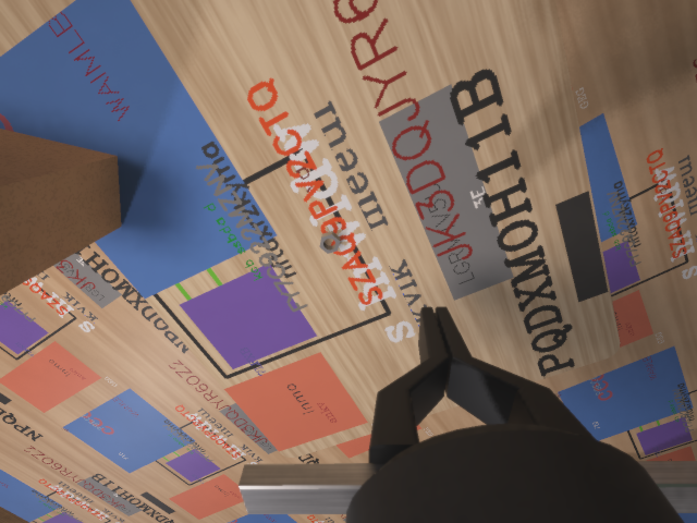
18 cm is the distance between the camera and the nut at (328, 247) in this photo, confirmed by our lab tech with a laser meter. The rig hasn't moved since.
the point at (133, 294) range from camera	20 cm.
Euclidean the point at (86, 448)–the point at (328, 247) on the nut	25 cm.
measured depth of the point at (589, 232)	18 cm.
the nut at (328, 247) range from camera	18 cm.
